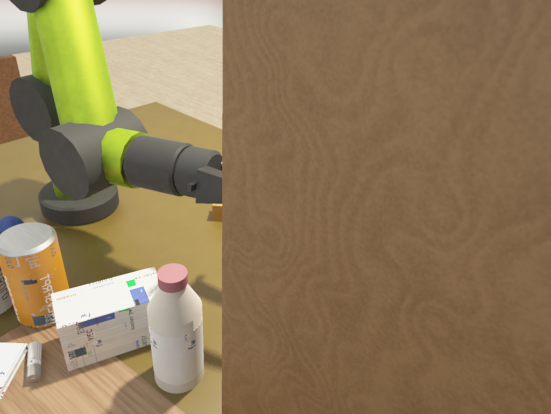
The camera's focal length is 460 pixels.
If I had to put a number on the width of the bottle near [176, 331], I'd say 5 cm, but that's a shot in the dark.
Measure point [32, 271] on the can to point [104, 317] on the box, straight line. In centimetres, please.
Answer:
Roughly 10.4 cm.
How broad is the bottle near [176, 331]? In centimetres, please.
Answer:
Roughly 5.5 cm.
